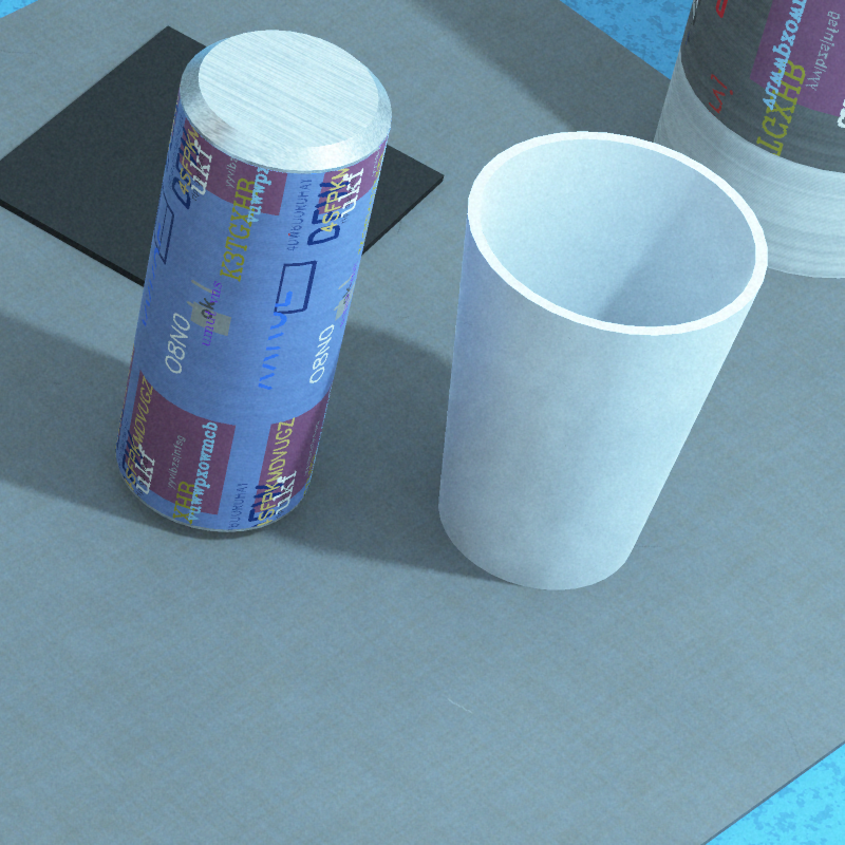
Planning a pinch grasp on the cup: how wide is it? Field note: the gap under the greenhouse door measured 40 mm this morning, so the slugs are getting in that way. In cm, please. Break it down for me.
Depth ≈ 103.3 cm
Endpoints: (459, 302), (695, 417)
Apparent size = sqrt((695 - 459)^2 + (417 - 302)^2) = 263 px
Focal length ≈ 4060 px
Real size = depth * apparent size / focal length = 103.3 * 263 / 4060 = 6.7 cm
